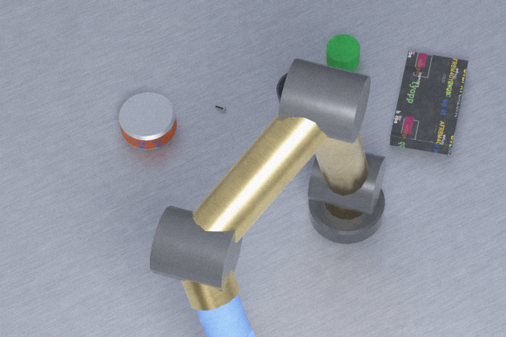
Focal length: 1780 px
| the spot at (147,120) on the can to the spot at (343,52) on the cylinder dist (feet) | 1 |
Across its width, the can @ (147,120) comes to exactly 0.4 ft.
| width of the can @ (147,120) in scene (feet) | 0.4 |
